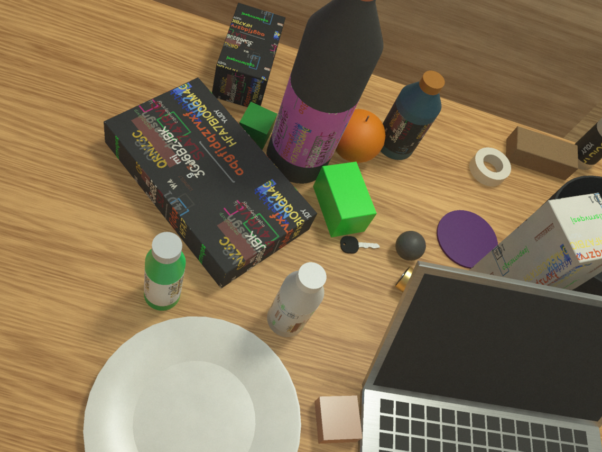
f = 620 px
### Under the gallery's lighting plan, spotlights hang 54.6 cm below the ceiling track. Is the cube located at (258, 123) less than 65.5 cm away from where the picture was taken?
Nope

